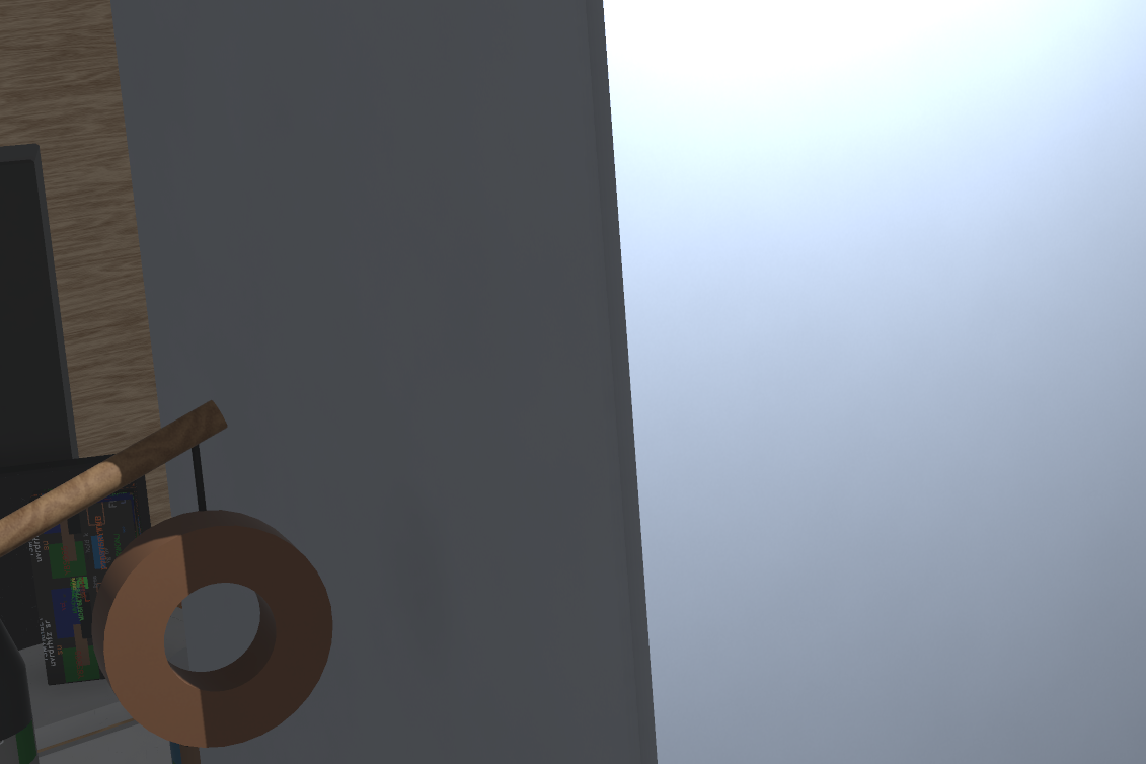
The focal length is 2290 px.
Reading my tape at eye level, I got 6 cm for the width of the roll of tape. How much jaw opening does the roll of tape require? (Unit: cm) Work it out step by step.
Real span = 6.0 cm (as stated)
No estimate is needed, so the answer is 6.0 cm.
